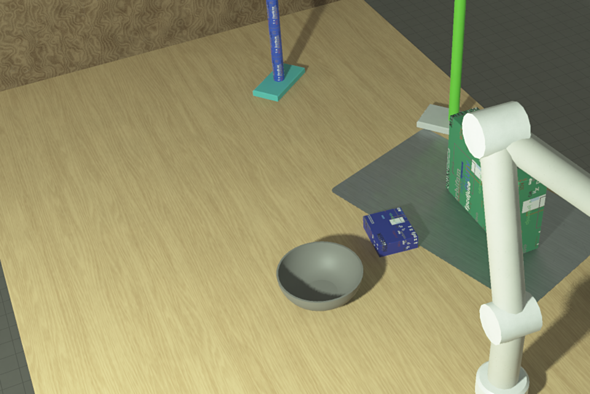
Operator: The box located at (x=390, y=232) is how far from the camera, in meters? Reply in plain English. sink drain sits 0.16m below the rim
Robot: The depth is 1.52m.
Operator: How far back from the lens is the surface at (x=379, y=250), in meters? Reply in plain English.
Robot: Approximately 1.5m.
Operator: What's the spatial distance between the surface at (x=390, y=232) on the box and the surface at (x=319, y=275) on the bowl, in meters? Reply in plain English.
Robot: ~0.14m
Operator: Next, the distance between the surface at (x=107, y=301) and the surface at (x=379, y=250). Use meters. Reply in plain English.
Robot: roughly 0.46m
